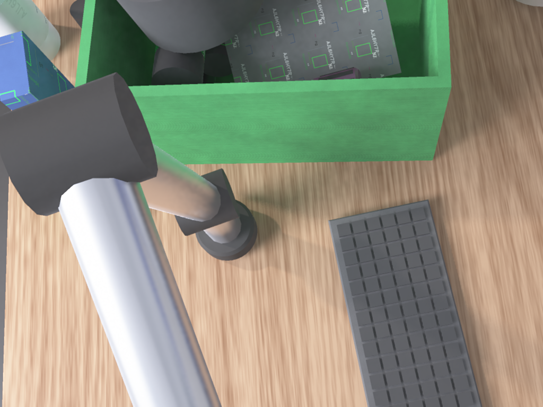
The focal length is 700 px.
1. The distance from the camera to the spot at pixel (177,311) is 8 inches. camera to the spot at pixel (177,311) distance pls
8 inches
